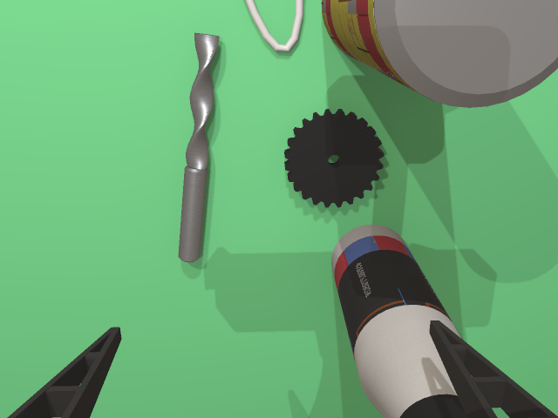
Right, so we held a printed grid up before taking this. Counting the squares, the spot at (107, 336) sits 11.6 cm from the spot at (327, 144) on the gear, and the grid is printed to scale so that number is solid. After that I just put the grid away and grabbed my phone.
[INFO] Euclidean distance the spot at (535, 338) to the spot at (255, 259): 14.4 cm
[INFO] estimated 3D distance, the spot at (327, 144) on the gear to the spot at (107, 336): 11.6 cm
